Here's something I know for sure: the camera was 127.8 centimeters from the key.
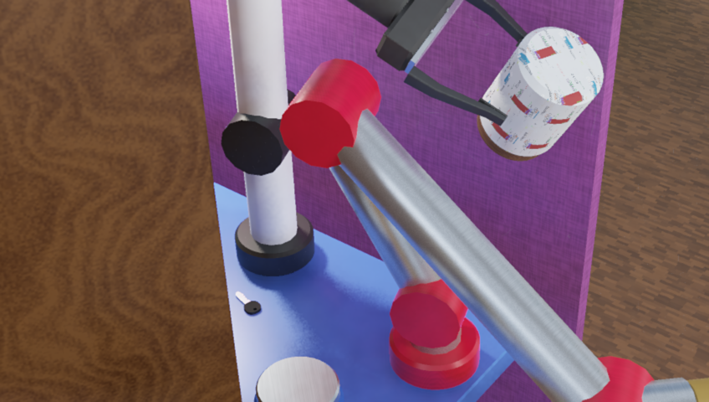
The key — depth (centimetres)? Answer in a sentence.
It's 127.8 centimeters.
